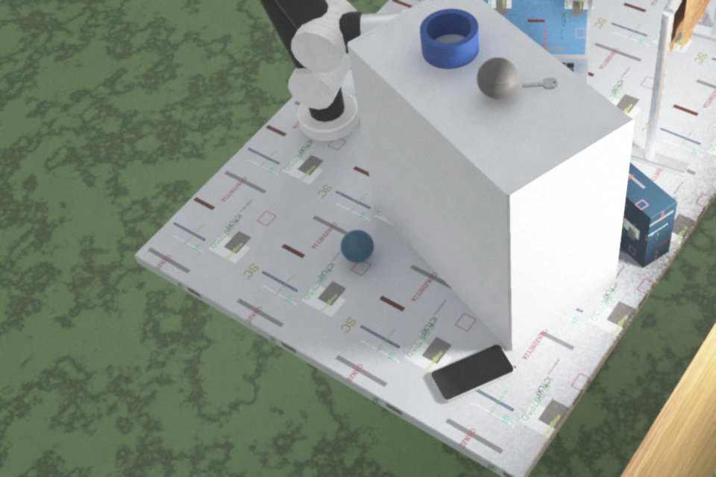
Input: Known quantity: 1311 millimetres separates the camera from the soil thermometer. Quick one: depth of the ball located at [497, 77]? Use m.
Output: That's 1.7 m.
